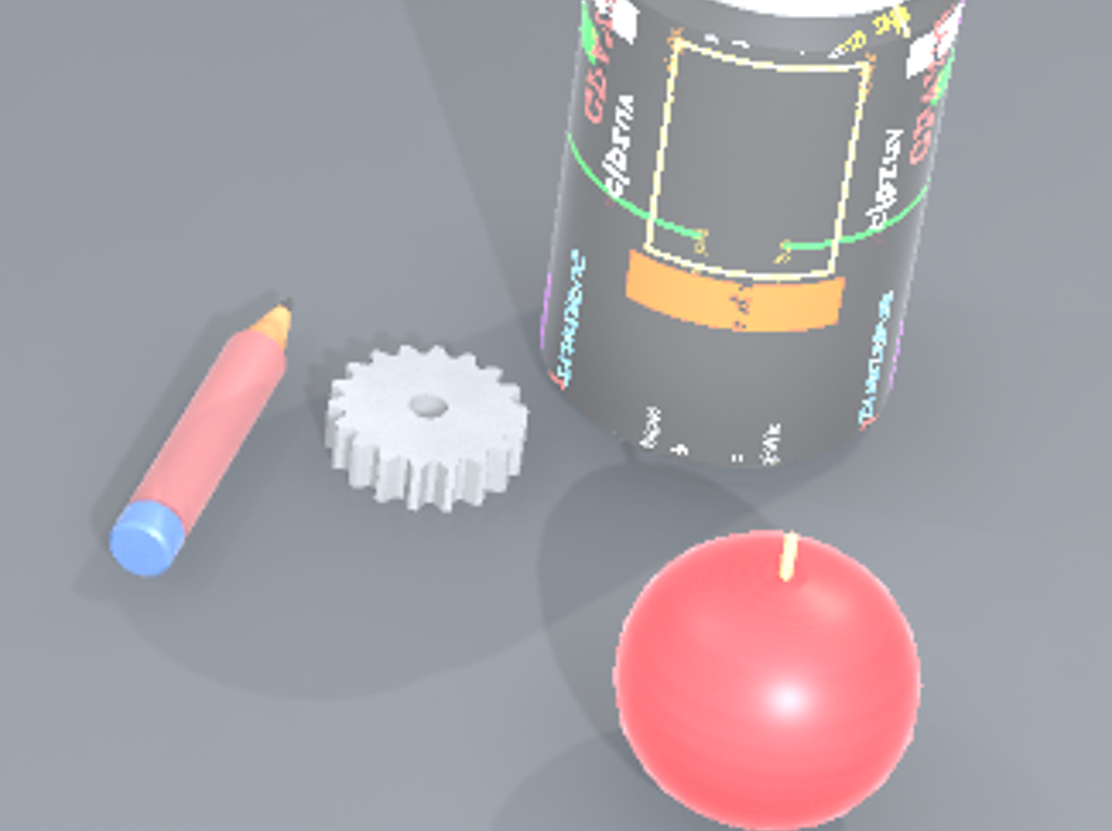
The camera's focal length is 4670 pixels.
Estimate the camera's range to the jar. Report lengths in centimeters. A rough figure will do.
100 centimeters
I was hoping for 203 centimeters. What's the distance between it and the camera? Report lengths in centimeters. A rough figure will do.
100 centimeters
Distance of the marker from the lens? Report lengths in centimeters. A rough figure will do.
103 centimeters
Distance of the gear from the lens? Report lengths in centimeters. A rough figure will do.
105 centimeters
